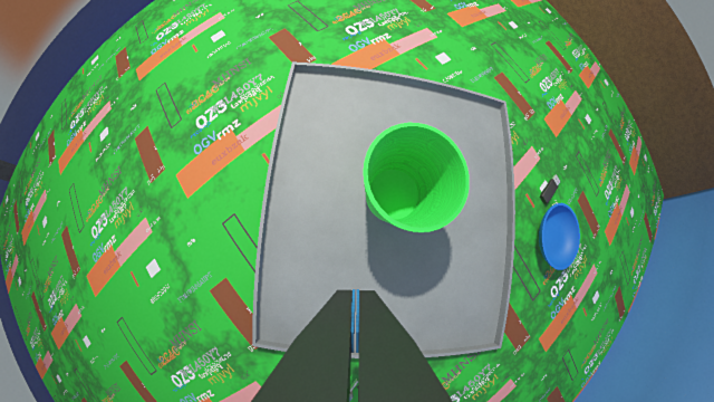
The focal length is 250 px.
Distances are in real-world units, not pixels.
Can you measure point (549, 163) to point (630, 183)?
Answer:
roughly 30.5 cm
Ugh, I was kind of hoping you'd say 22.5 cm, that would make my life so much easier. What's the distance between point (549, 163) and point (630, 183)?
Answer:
roughly 30.5 cm
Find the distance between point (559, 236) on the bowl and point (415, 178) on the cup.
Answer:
roughly 22.5 cm
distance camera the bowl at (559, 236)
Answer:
roughly 26.3 cm
